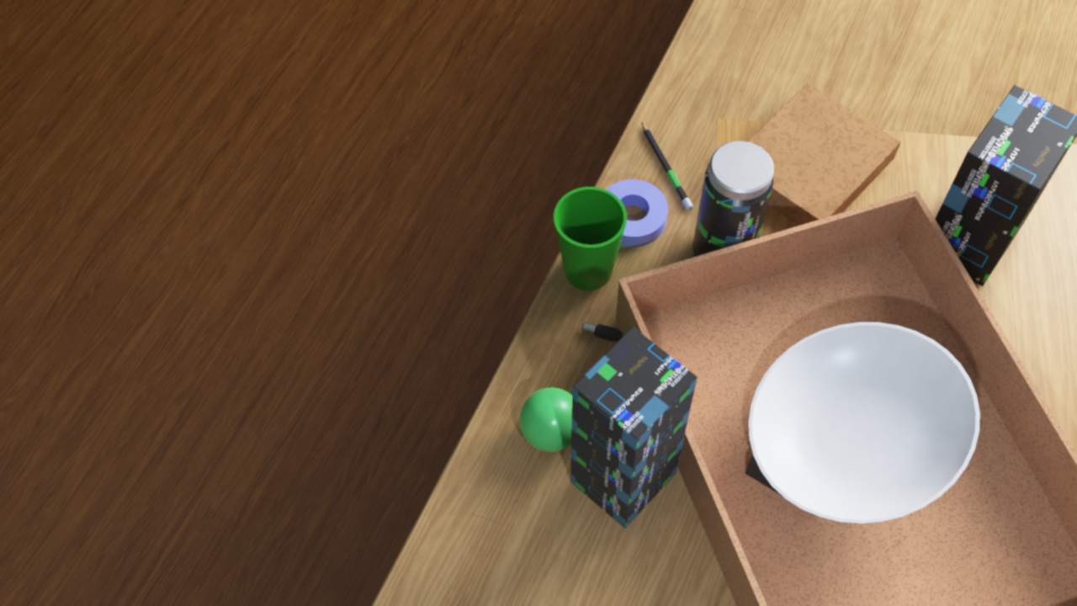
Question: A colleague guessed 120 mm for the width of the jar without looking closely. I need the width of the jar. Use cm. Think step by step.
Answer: Depth ≈ 107.8 cm
Opposite edges: (700, 195), (767, 207)
Size in pixels = sqrt((767 - 700)^2 + (207 - 195)^2) = 68 px
Focal length ≈ 1200 px
True size = depth * size in pixels / focal length = 107.8 * 68 / 1200 = 6.1 cm
